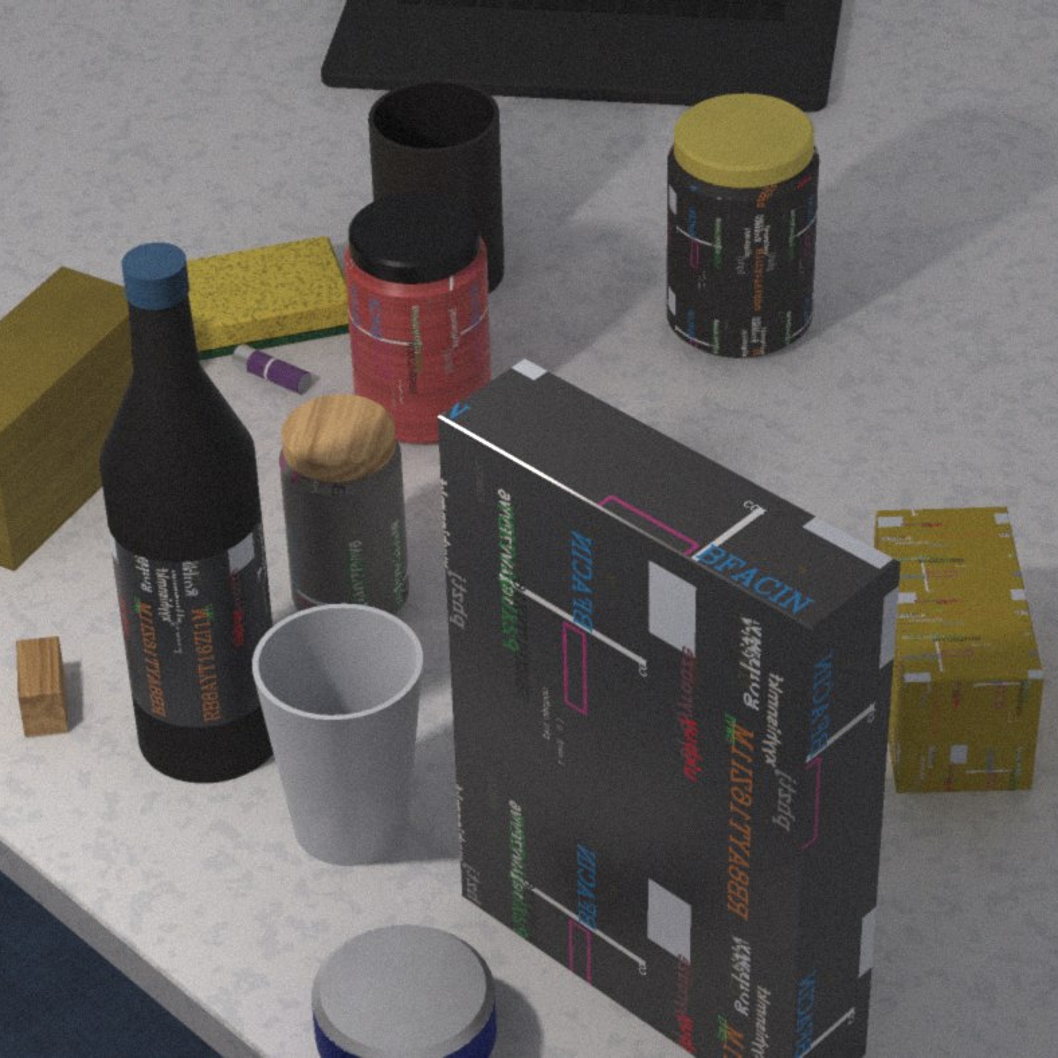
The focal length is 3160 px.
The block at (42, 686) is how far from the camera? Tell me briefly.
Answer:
About 1.6 m.
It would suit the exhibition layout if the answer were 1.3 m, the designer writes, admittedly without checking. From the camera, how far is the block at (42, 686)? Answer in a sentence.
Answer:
I'd estimate 1.6 m.
